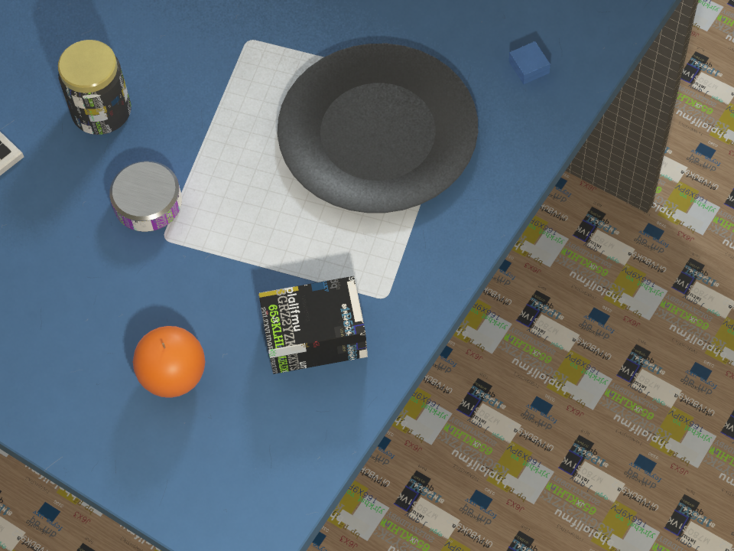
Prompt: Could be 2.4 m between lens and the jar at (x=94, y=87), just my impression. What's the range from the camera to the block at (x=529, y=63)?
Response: 2.18 m

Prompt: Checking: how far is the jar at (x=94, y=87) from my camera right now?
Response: 2.09 m

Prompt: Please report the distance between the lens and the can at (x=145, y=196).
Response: 2.09 m

